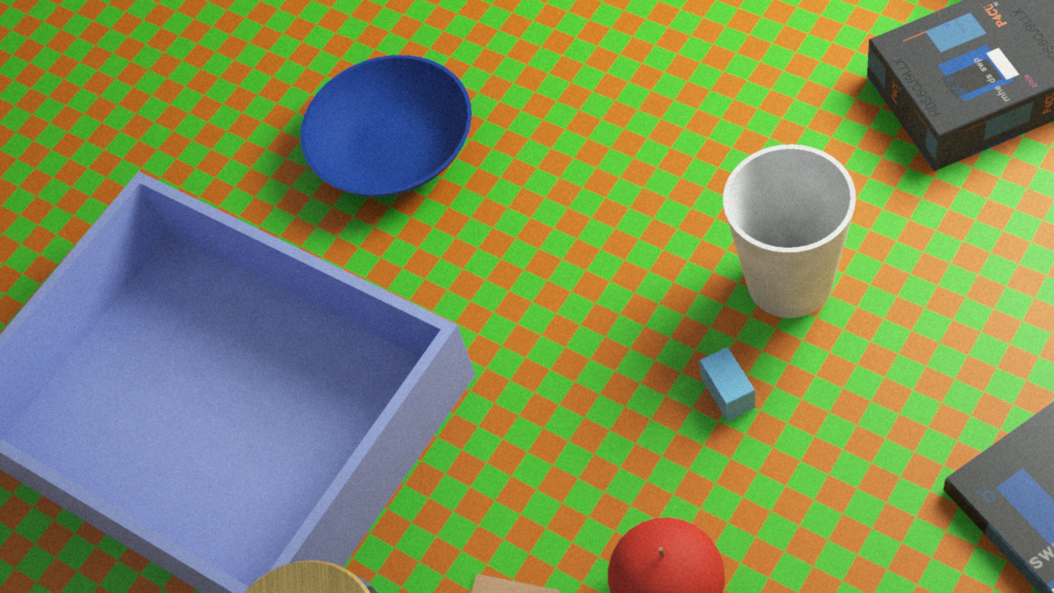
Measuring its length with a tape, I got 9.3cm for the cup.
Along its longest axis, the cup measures 9.3cm.
